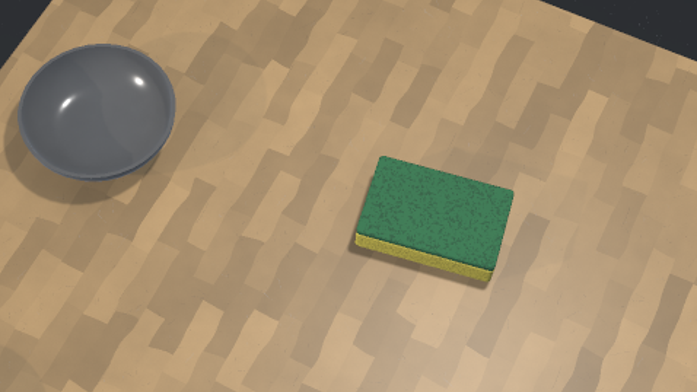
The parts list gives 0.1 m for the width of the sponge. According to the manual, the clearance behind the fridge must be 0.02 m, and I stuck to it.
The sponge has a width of 0.1 m.
